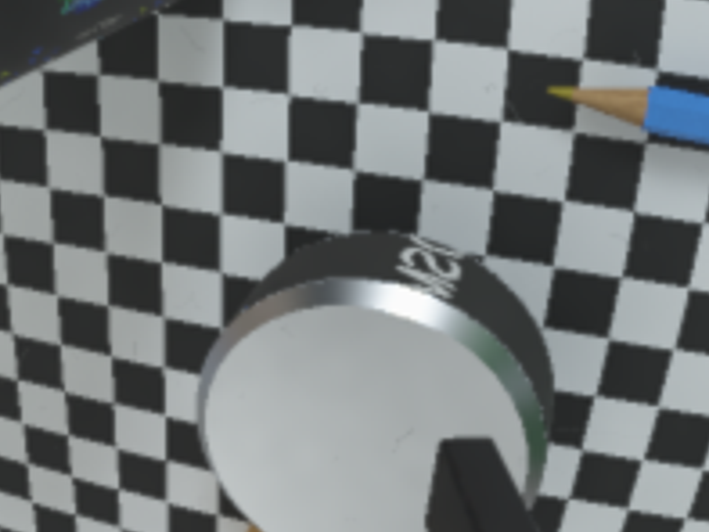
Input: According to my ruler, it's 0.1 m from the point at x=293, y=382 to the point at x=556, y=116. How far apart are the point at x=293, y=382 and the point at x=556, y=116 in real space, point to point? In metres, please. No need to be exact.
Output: From what you told me, 0.1 m.
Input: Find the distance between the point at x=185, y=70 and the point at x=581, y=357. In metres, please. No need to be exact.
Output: It comes to 0.14 m.
